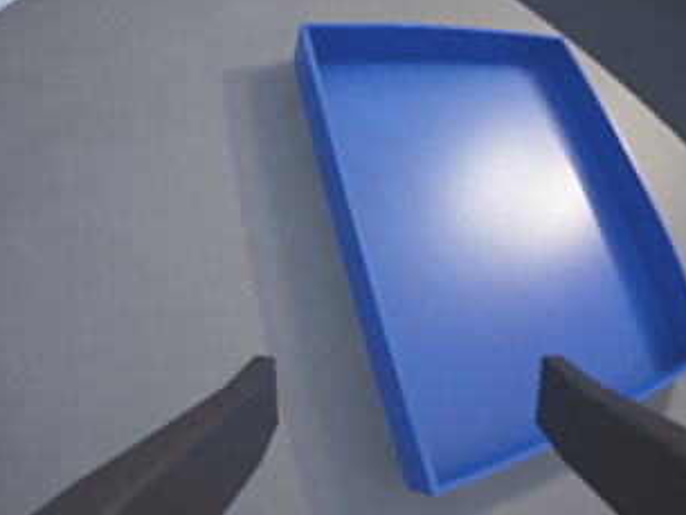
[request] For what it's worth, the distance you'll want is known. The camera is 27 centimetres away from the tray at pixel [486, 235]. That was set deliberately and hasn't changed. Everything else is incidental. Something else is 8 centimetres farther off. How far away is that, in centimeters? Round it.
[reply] 35 centimetres
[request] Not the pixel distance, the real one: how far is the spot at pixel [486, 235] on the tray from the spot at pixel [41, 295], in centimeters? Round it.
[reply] around 25 centimetres
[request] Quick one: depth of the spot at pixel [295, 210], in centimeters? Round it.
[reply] around 26 centimetres
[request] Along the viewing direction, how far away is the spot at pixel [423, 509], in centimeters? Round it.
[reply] around 21 centimetres
